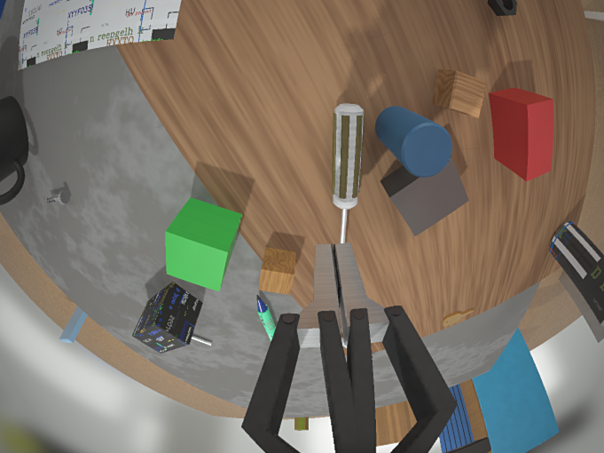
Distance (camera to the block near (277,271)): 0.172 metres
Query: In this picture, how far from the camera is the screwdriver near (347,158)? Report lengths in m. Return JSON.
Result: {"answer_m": 0.129}
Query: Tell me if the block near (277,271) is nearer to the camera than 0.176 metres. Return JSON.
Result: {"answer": true}
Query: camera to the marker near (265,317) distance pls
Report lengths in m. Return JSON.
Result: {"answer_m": 0.232}
